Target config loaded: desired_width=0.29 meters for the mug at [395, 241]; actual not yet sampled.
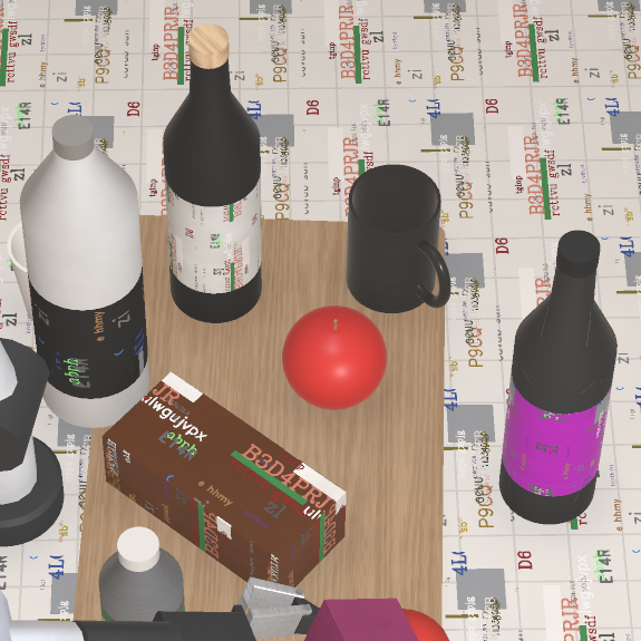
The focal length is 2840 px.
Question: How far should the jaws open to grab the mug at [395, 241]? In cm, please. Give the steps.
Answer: Distance from the camera ≈ 229.5 cm
Opposite edges: (347, 244), (438, 233)
Size in the image = √((438 − 347)² + (244 − 233)²) = 92 px
Physical size = distance from the camera × size in the image / focal length = 229.5 × 92 / 2840 = 7.4 cm
